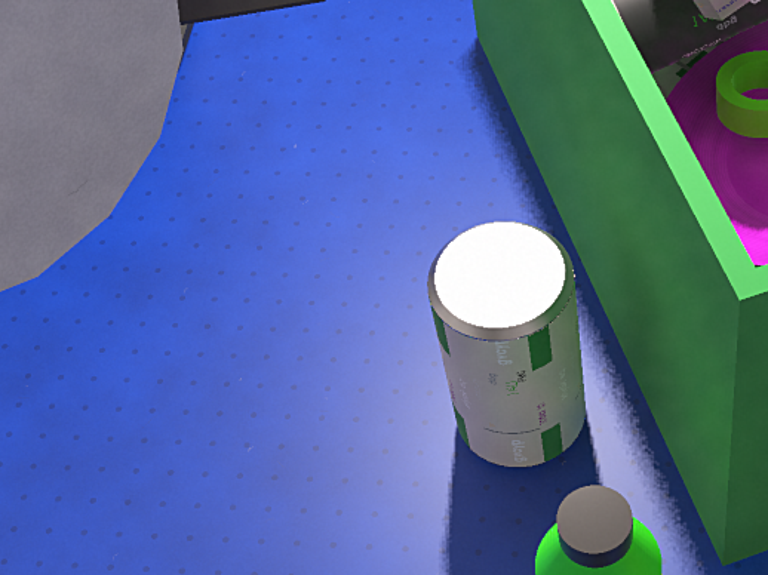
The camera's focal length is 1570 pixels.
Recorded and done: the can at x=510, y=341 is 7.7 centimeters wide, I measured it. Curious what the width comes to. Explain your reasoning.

Actual size = 7.7 cm, as given
There's nothing to calculate: the width is 7.7 cm.
